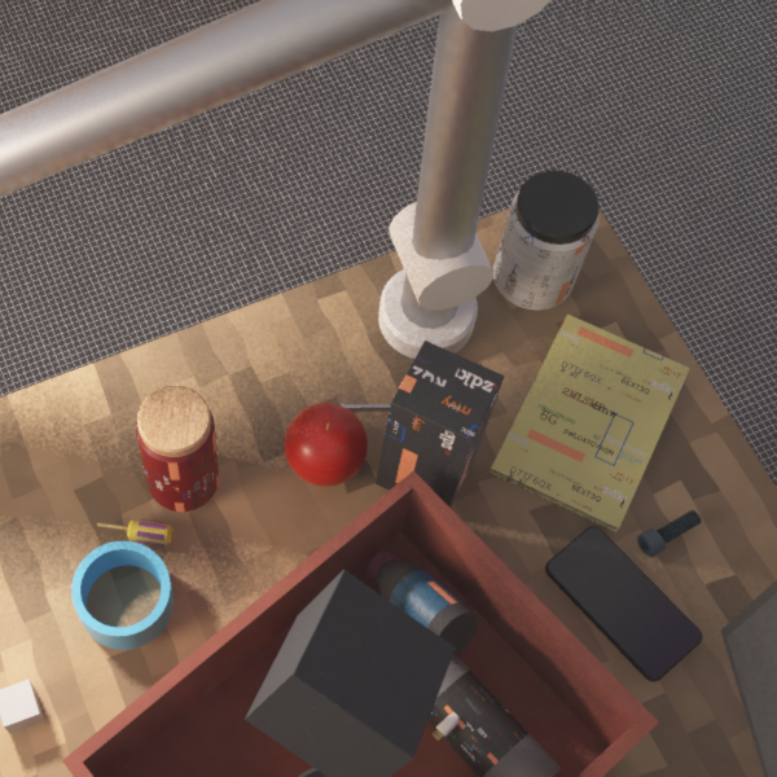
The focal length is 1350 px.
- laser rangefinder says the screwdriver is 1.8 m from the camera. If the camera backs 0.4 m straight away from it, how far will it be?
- That would be 2.2 m.
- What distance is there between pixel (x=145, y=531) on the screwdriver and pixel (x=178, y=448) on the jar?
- It comes to 0.192 m.
